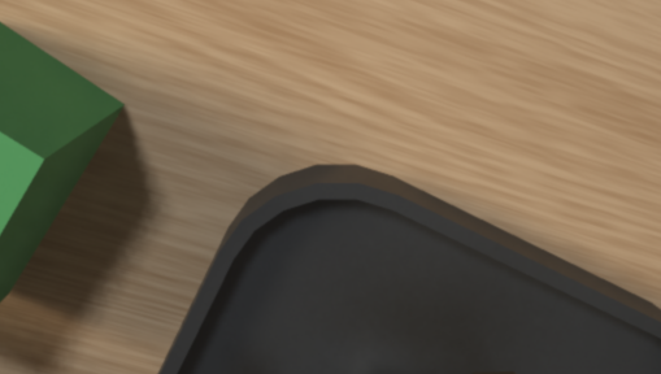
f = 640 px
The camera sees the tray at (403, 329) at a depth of 21.9 cm.
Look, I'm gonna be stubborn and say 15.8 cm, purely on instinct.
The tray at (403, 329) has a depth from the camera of 21.9 cm.
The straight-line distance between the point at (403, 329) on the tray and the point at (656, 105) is 10.8 cm.
